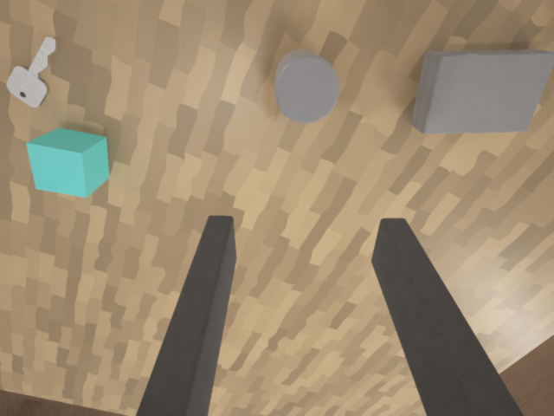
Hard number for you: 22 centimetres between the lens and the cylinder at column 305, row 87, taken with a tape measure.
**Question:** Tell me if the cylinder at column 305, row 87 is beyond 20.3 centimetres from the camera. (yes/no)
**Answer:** Yes

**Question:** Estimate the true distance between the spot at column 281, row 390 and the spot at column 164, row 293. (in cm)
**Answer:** ~29.1 centimetres

